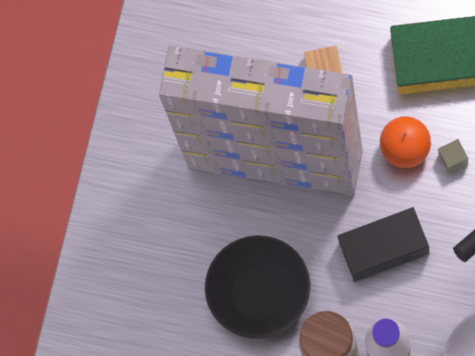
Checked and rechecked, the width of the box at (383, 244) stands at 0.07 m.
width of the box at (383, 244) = 0.07 m
